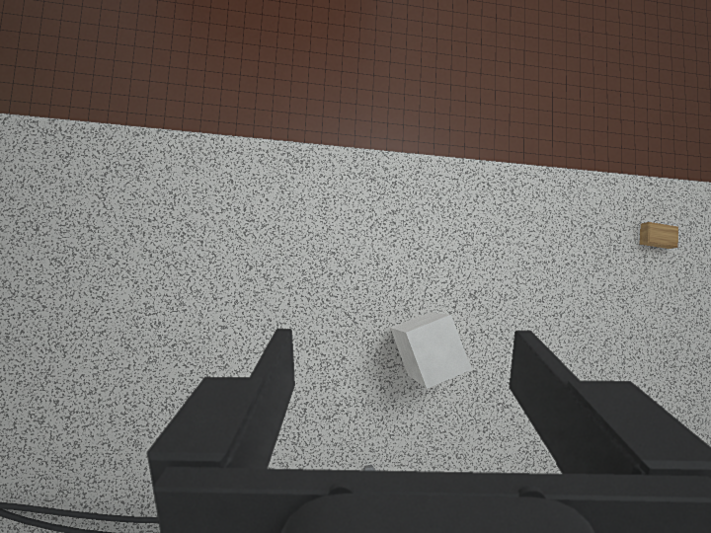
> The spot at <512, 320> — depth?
42 centimeters
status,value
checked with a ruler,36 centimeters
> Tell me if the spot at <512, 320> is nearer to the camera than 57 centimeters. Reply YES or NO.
YES
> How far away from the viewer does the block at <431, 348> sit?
29 centimeters
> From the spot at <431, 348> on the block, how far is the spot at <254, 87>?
102 centimeters
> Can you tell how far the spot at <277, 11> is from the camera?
111 centimeters
